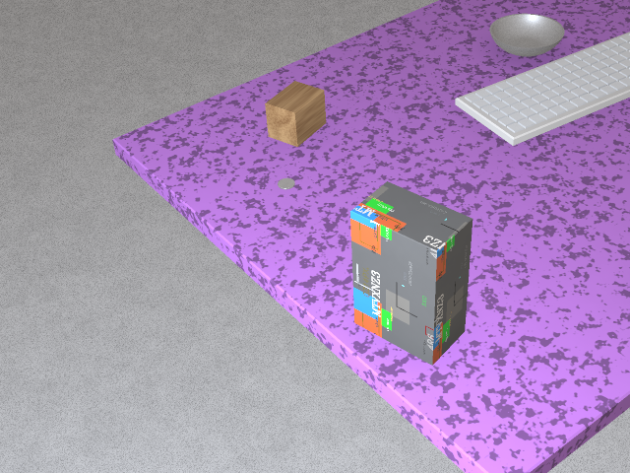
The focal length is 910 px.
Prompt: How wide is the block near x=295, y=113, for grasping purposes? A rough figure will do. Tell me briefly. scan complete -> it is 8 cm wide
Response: 8 cm

